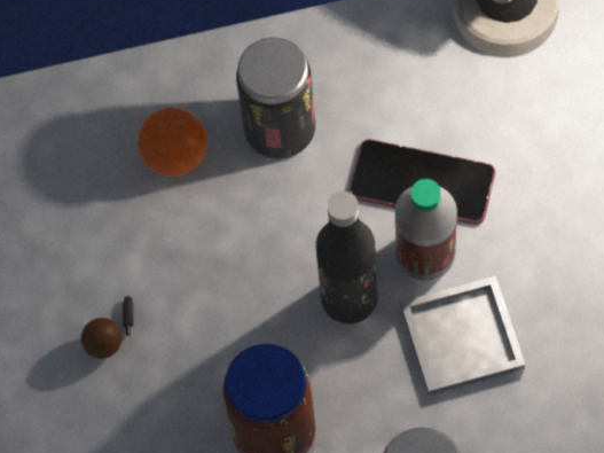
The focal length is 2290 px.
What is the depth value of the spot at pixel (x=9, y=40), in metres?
3.27 m
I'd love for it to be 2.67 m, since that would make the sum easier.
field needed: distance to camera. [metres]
3.27 m
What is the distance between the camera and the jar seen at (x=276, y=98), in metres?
2.35 m
